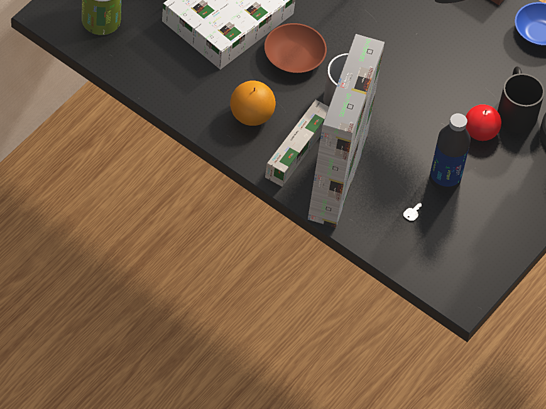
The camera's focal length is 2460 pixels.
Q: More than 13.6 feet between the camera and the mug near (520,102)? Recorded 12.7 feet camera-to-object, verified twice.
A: No
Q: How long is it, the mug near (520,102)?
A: 0.3 feet
